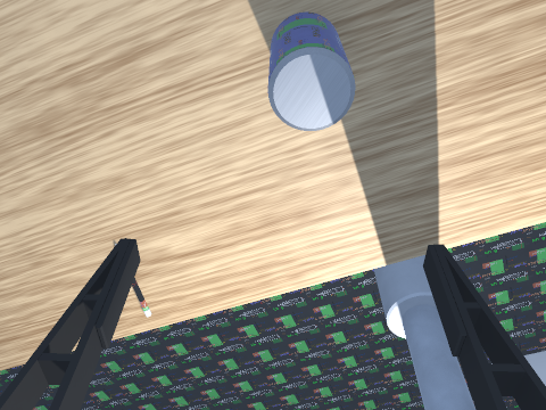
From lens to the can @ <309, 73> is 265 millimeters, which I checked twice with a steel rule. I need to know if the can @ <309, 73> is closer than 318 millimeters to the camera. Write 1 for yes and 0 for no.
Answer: 1
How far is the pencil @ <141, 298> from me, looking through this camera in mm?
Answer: 480 millimeters.
